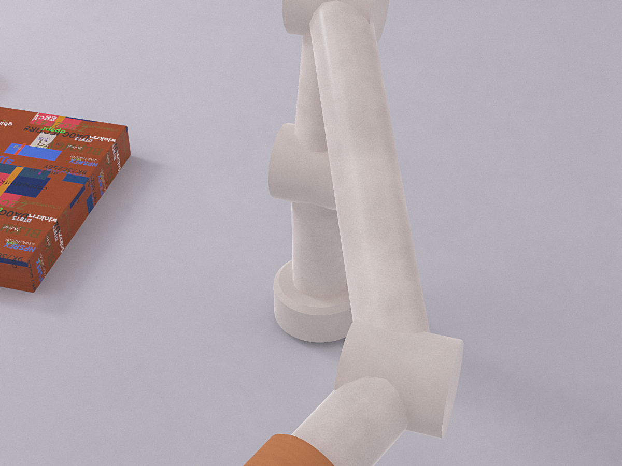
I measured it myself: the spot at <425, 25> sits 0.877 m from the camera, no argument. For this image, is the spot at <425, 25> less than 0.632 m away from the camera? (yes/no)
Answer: no
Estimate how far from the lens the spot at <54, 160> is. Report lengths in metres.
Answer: ~0.685 m
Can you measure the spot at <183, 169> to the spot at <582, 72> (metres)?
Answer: ~0.319 m
